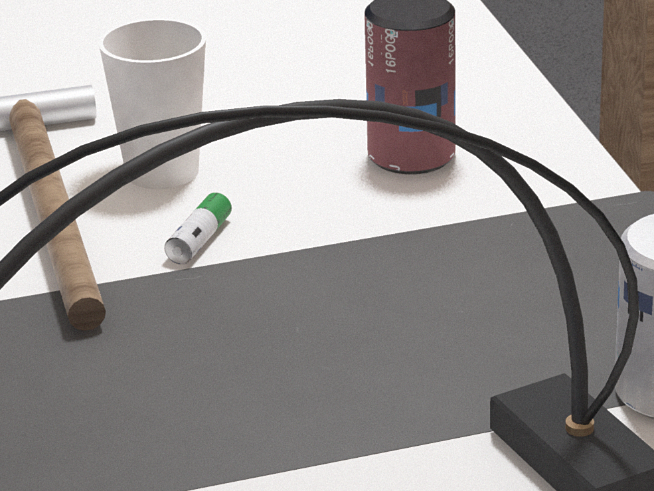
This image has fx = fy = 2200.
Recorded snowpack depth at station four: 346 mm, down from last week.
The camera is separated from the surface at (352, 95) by 1746 mm.
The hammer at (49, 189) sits 1565 mm from the camera.
